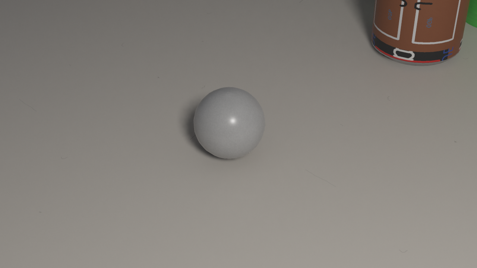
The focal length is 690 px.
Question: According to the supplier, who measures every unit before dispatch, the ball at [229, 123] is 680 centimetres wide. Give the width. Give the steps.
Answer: 680 centimetres can't be right, so I'll go by the picture.
Distance from the camera: about 40.1 cm
Edges: (204, 97), (254, 147)
Apparent size = sqrt((254 - 204)^2 + (147 - 97)^2) = 71 px
True size = distance from the camera * apparent size / focal length = 40.1 * 71 / 690 = 4.1 cm
